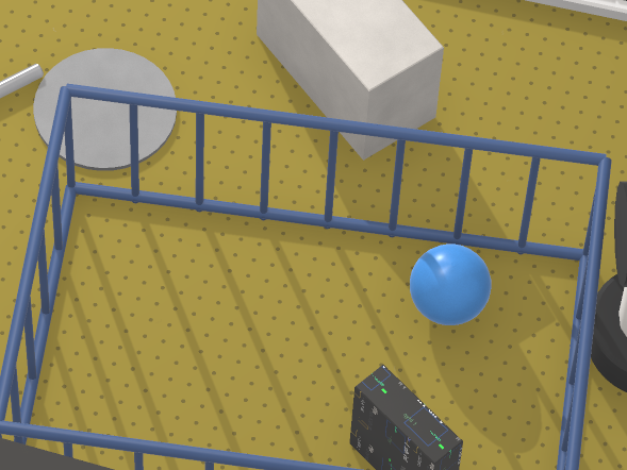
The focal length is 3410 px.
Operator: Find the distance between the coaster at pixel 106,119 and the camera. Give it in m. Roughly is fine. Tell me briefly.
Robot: 2.5 m or so.
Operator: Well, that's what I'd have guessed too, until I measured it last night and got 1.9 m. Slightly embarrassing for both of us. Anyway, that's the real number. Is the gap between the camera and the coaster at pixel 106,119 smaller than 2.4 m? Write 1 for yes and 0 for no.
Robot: 1
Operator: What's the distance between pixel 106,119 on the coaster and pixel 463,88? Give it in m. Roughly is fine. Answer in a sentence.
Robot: It comes to 0.2 m.
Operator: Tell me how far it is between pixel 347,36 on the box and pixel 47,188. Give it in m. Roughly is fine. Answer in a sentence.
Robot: It comes to 0.2 m.
